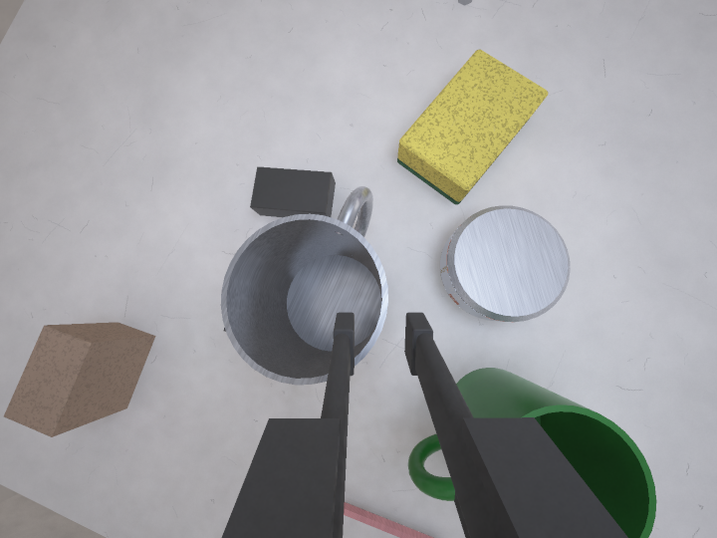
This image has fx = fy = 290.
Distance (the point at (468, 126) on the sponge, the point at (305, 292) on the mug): 19 cm
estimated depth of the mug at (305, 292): 24 cm
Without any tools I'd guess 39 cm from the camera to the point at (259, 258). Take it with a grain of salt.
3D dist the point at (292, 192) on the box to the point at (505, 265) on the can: 17 cm
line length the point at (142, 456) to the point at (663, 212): 47 cm
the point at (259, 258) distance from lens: 17 cm
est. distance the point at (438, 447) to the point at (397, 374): 6 cm
